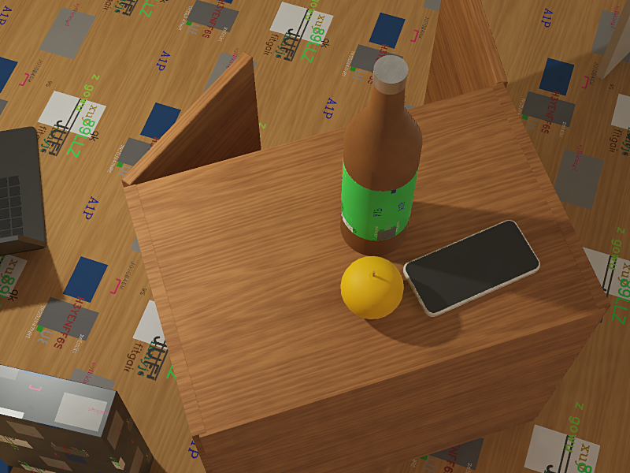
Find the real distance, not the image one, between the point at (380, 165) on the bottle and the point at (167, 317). ~304 mm.
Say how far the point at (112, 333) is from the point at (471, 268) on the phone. ~646 mm.
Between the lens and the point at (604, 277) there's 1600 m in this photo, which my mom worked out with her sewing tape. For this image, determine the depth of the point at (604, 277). Roughly 1603 mm. The 1600 m figure must have the wrong number or unit.
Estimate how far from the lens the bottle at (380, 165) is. ~984 mm.
